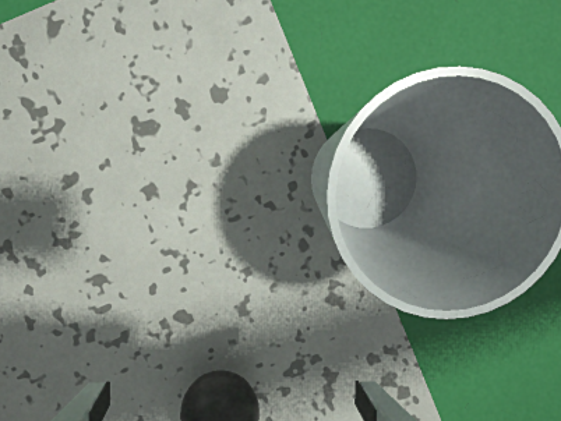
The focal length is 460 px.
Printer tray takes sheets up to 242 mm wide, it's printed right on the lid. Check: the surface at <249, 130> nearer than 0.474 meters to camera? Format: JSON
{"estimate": true}
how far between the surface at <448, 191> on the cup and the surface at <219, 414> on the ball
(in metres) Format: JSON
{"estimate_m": 0.159}
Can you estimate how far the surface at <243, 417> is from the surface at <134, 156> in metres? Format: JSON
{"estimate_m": 0.149}
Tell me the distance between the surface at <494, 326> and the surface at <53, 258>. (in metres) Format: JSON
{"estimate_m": 0.261}
